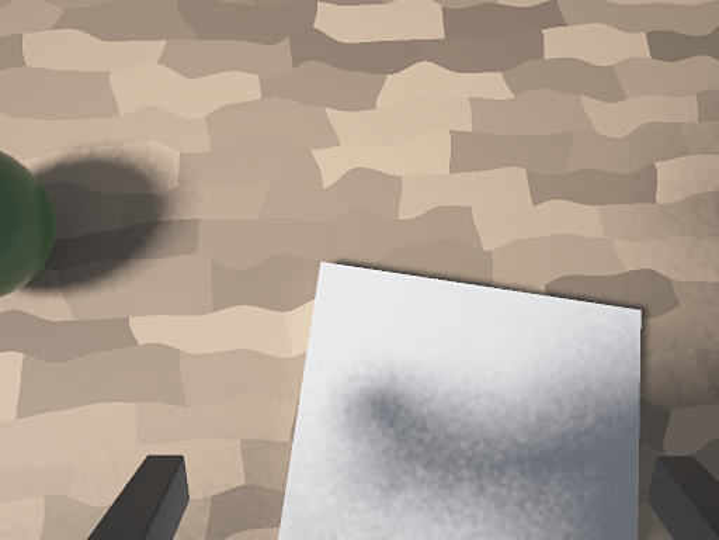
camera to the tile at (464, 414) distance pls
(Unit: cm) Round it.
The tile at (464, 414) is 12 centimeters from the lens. You said it's 12 centimeters.
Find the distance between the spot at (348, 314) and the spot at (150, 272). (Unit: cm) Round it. 5 centimeters
